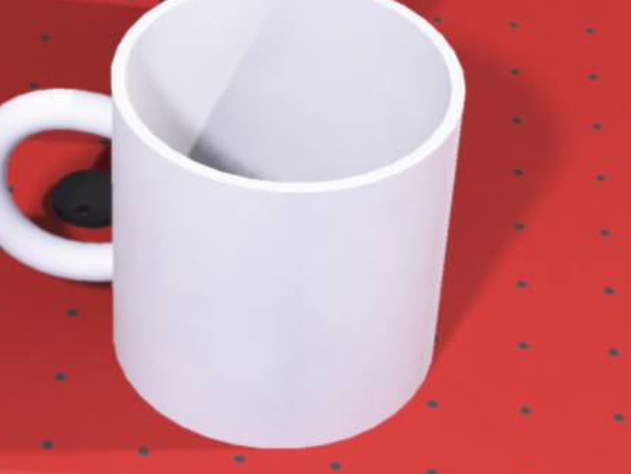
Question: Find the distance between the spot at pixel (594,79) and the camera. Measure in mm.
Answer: 685

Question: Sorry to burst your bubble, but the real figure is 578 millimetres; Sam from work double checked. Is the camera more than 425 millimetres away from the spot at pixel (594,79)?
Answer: Yes.

